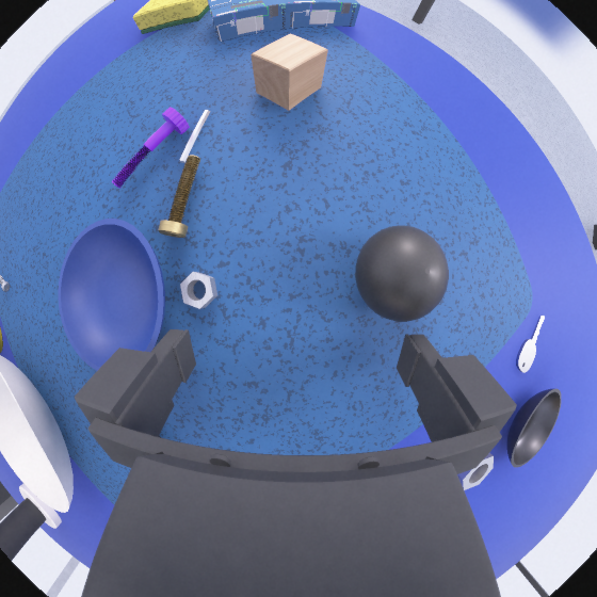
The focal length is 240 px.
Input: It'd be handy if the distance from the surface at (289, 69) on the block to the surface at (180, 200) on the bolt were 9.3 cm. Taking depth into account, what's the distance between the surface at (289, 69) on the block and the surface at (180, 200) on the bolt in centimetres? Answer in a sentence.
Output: A straight line from the surface at (289, 69) on the block to the surface at (180, 200) on the bolt would be 8.6 cm long.
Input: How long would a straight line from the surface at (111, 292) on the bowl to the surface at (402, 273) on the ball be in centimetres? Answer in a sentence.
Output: The 3D distance between the surface at (111, 292) on the bowl and the surface at (402, 273) on the ball comes to 15 cm.
